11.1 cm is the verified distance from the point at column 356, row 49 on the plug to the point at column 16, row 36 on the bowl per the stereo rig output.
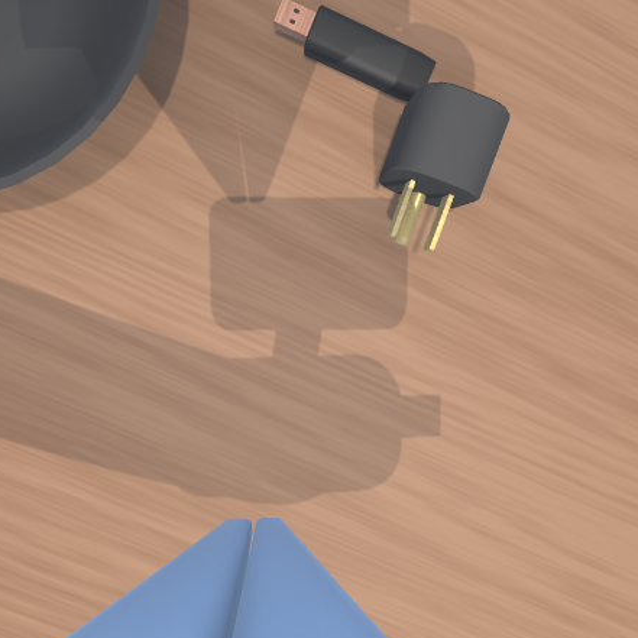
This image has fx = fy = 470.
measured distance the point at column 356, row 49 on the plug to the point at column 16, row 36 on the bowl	11.1 cm.
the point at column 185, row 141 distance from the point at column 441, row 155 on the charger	8.7 cm.
